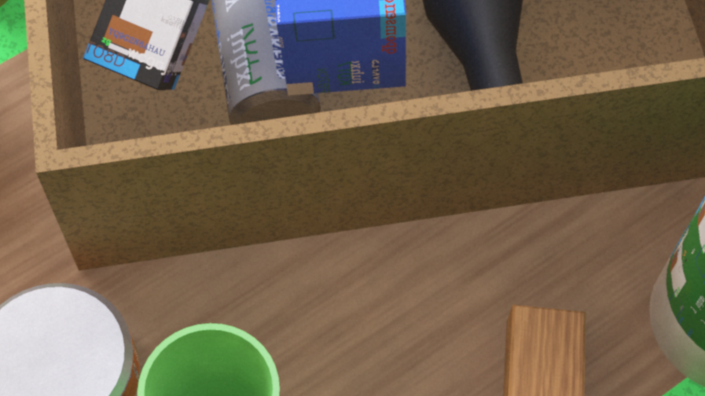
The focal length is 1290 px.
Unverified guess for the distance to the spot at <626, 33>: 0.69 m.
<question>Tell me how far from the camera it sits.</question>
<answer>The camera is 0.8 m from the spot at <626, 33>.</answer>
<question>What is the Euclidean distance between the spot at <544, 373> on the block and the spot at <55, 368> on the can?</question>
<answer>Looks like 0.25 m.</answer>
